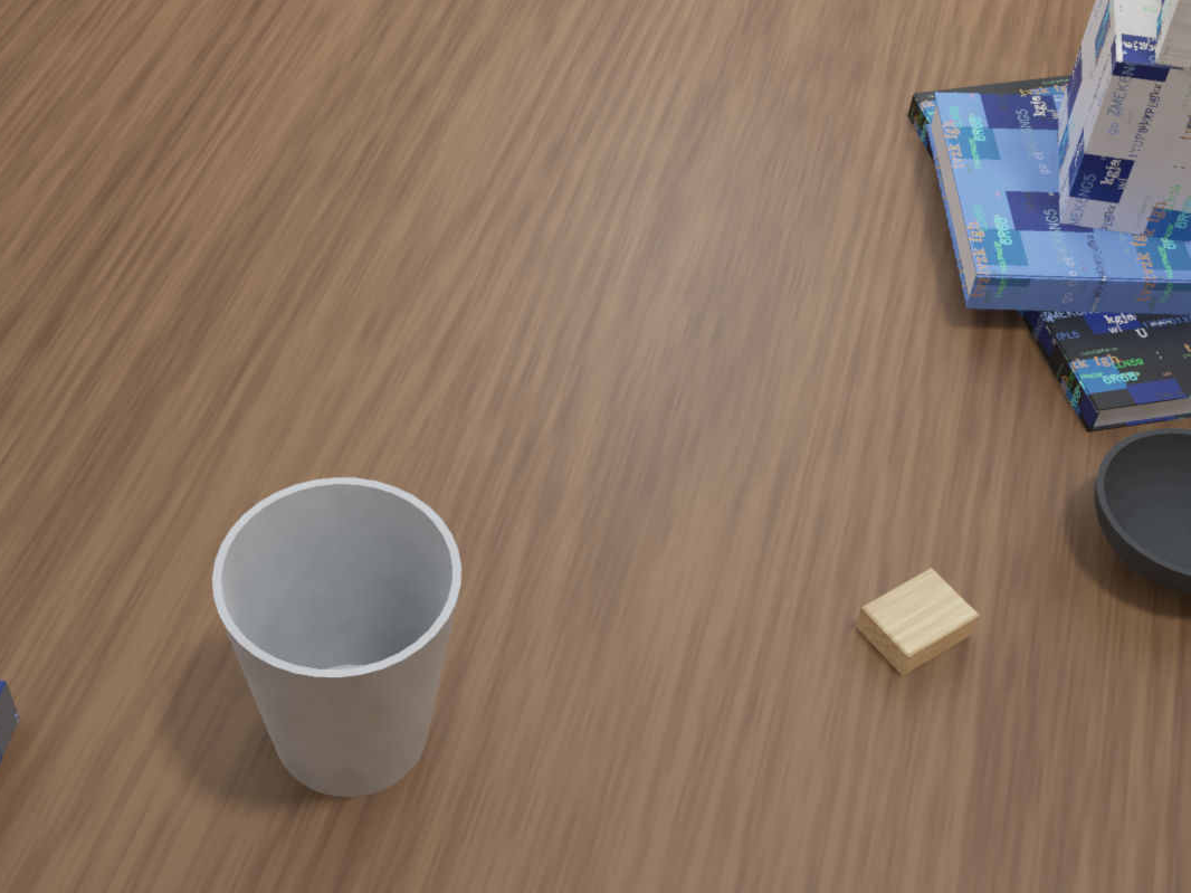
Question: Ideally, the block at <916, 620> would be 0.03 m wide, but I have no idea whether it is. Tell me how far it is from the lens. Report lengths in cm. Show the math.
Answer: Real span: about 4.1 cm
Endpoints: (875, 645), (959, 595)
Span in pixels = sqrt((959 - 875)^2 + (645 - 595)^2) = 98 px
Focal length: about 1710 px
Distance = focal length * real span / span in pixels = 1710 * 4.1 / 98 = 71.5 cm
